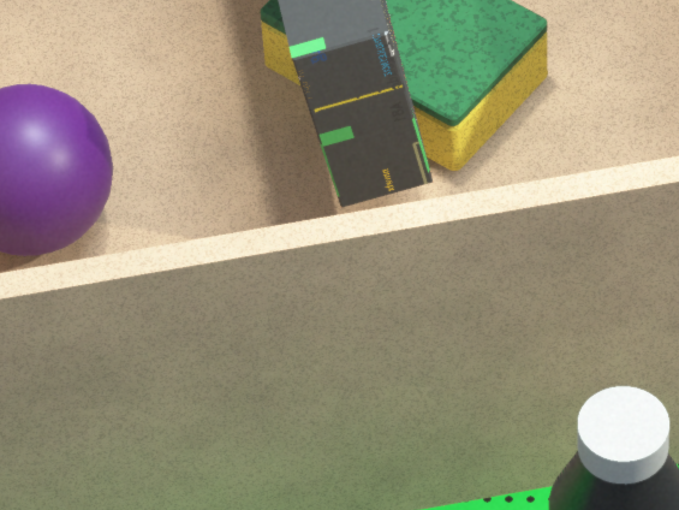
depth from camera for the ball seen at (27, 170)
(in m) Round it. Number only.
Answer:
1.5
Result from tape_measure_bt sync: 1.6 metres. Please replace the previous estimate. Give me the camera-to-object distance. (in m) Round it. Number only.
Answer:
1.6
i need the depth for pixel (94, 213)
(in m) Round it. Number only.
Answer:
1.6
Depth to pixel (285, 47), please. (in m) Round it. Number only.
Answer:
1.7
